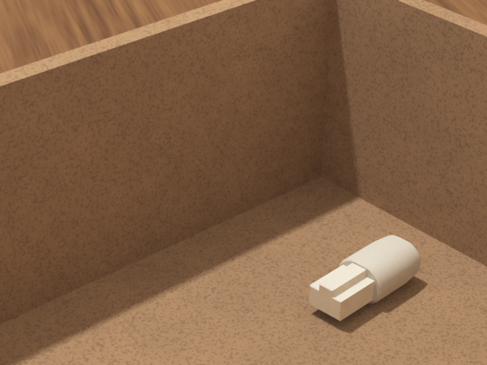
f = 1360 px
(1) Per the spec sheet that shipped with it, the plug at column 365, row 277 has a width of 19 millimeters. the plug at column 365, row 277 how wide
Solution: 19 millimeters.
